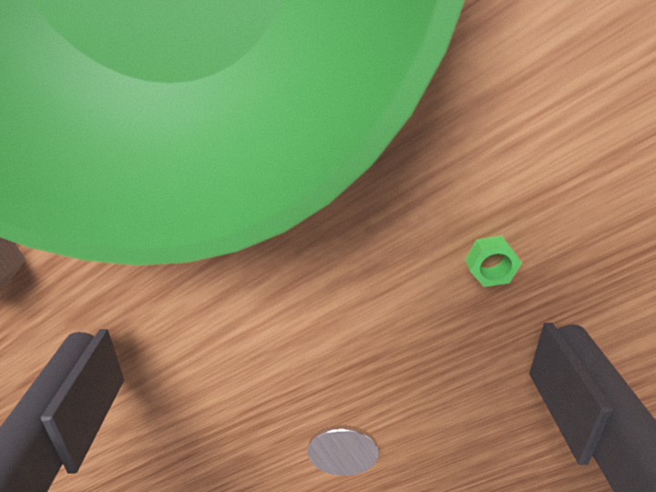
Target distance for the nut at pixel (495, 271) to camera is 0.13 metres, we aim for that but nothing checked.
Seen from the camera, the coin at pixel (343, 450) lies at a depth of 0.14 metres.
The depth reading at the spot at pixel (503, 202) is 0.1 metres.
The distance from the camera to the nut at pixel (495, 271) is 0.1 metres.
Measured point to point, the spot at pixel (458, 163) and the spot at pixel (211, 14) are 0.05 metres apart.
